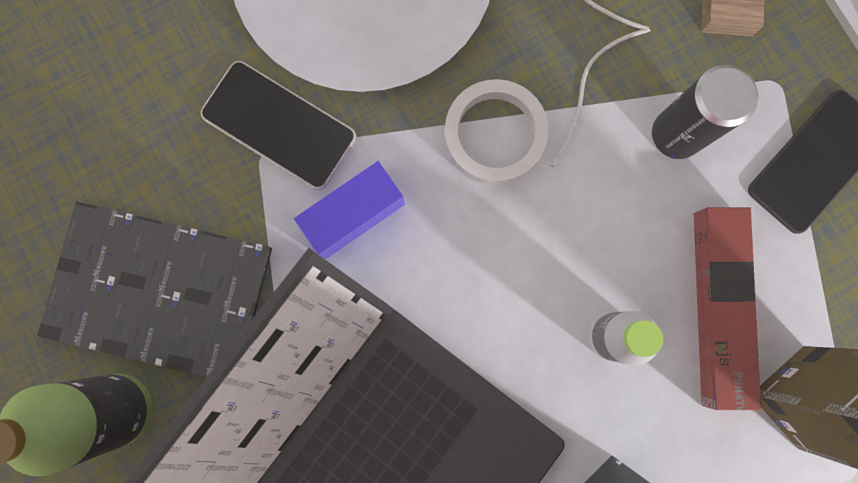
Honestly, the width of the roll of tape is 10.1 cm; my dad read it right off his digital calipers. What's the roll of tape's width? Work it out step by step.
True span ≈ 10.1 cm (your figure)
No estimate is needed, so the answer is 10.1 cm.
